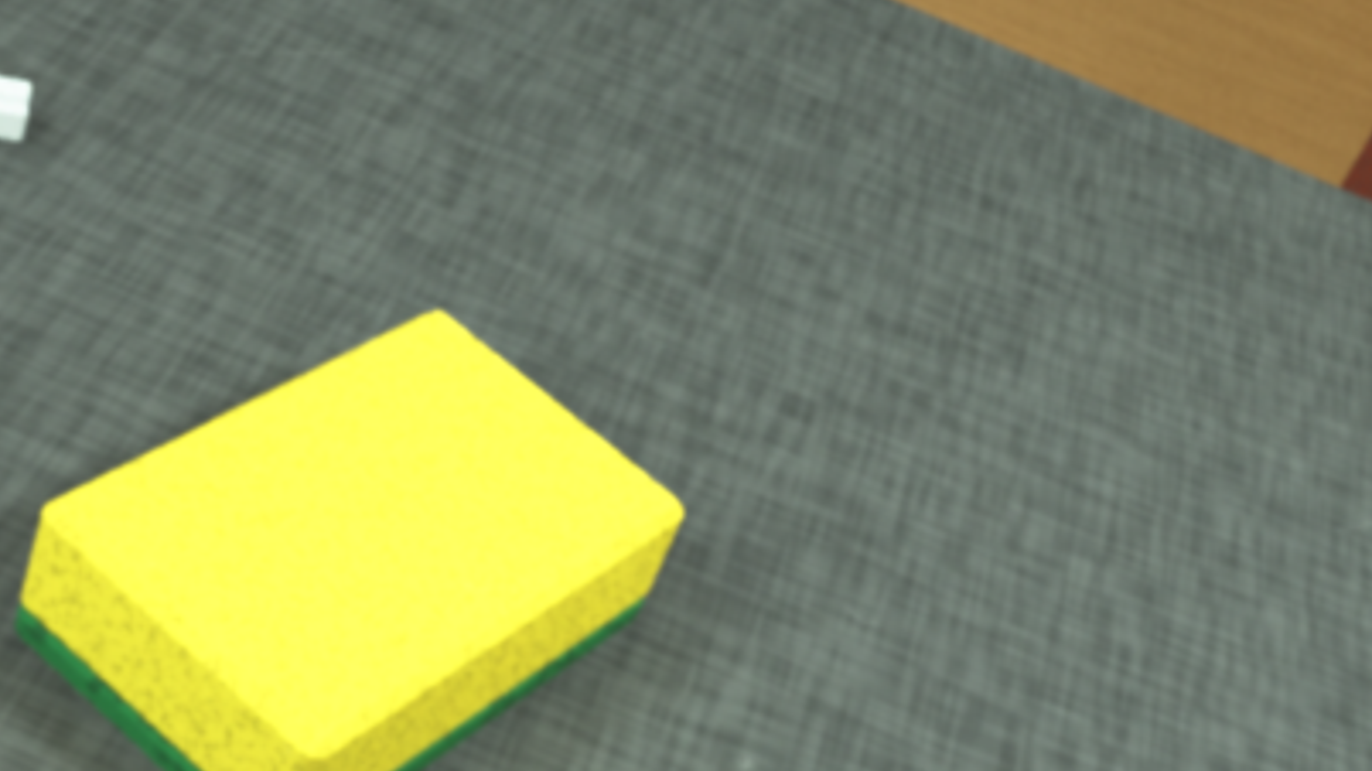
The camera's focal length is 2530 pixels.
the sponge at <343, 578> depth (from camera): 41.7 cm
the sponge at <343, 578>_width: 6.8 cm
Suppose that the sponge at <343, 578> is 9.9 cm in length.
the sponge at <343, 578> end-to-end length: 9.9 cm
